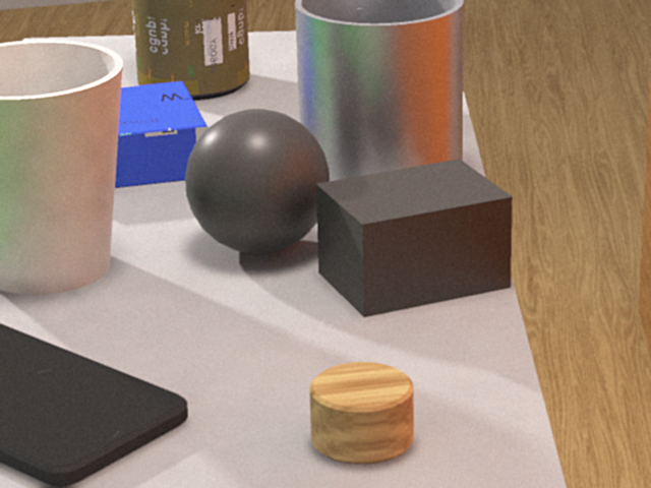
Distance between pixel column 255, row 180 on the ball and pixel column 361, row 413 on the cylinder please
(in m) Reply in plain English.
It's about 0.179 m.
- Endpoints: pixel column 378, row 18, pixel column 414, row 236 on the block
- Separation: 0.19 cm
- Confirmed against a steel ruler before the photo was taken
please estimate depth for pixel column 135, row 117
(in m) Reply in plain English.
It's 0.95 m away.
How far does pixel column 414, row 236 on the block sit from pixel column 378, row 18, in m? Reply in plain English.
I think there's been a mix-up: it looks like 0.192 m, not 0.19 cm.
